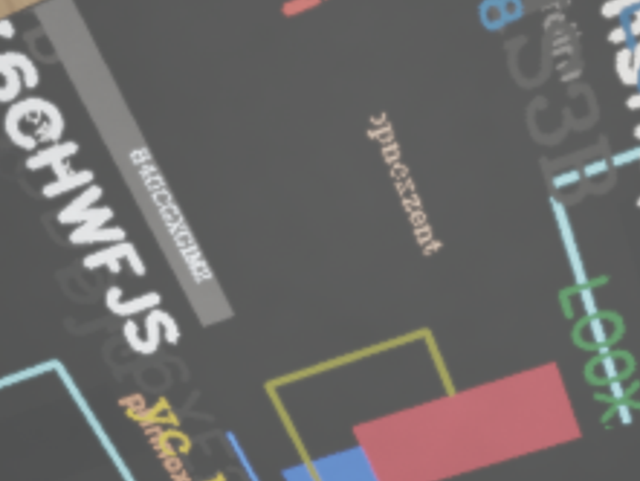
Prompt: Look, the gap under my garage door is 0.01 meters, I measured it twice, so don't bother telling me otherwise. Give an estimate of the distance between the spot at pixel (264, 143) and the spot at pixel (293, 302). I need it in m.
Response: 0.036 m

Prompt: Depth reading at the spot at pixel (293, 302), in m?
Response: 0.184 m

